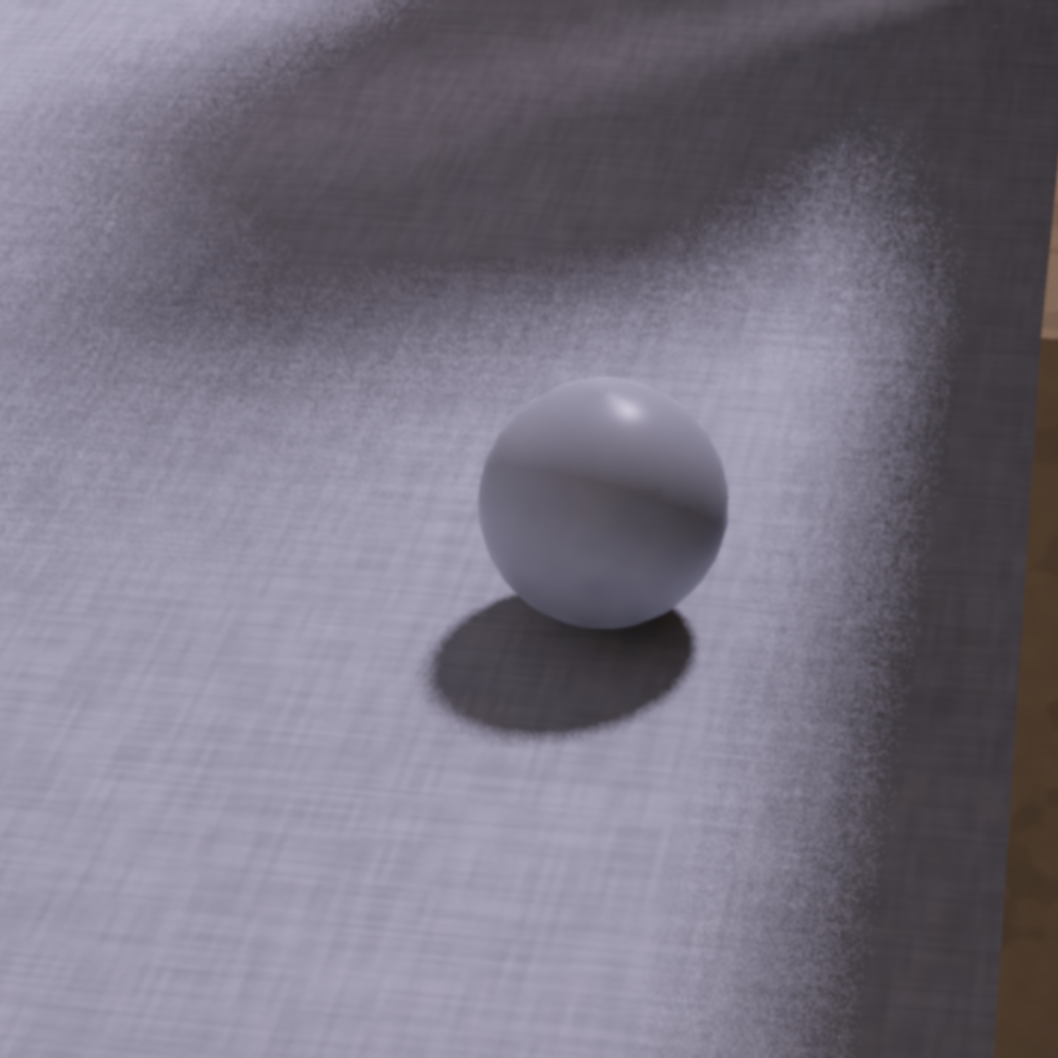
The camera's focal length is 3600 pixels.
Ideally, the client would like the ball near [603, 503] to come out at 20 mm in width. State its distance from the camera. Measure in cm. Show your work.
Physical size ≈ 2.5 cm
Endpoints: (479, 503), (728, 503)
Apparent size = 728 − 479 = 249 px
Distance = focal length × physical size ÷ apparent size = 3600 × 2.5 ÷ 249 = 36.1 cm
